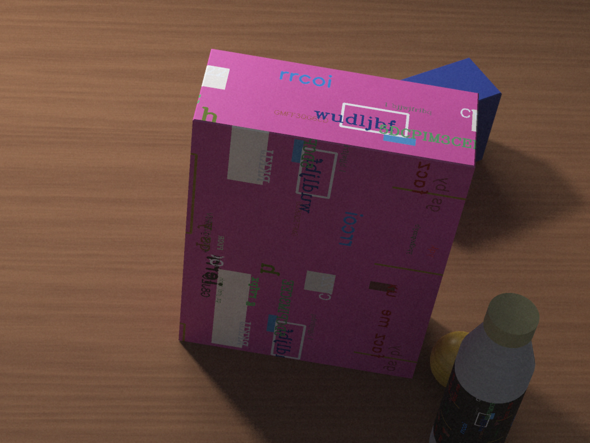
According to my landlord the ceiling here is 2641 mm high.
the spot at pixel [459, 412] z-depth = 803 mm
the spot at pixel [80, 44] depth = 1077 mm
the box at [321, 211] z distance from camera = 779 mm
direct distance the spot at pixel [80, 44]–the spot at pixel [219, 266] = 327 mm
